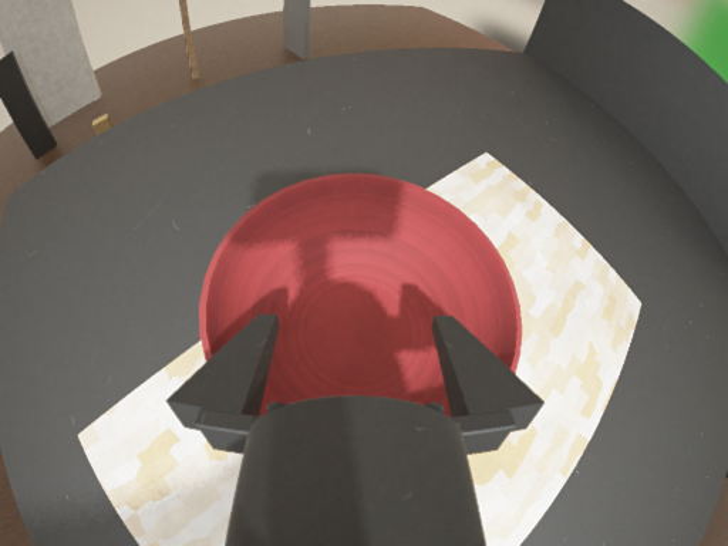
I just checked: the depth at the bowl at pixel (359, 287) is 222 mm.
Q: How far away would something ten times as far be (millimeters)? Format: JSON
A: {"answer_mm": 2220}
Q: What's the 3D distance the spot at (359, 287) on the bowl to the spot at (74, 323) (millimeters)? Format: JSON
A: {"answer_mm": 248}
